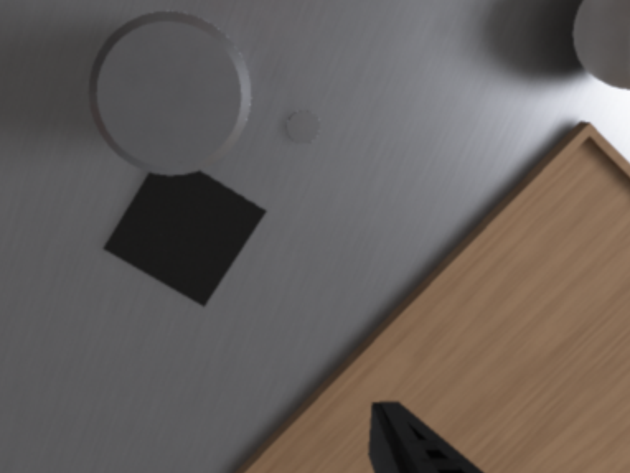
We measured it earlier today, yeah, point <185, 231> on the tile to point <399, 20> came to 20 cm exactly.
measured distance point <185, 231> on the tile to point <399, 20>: 20 cm
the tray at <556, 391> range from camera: 53 cm
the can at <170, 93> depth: 30 cm
